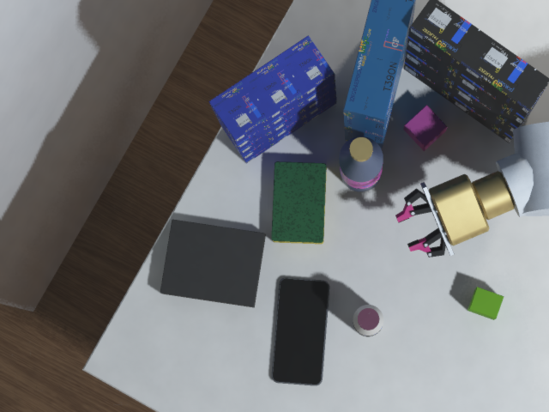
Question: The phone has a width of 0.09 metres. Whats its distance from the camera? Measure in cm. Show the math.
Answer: Physical size: about 9.0 cm, as given
Edge pixels: (276, 329), (325, 333)
Apparent size = sqrt((325 - 276)^2 + (333 - 329)^2) = 49 px
Focal length: about 1720 px
Distance from the camera = focal length * physical size / apparent size = 1720 * 9.0 / 49 = 315.9 cm
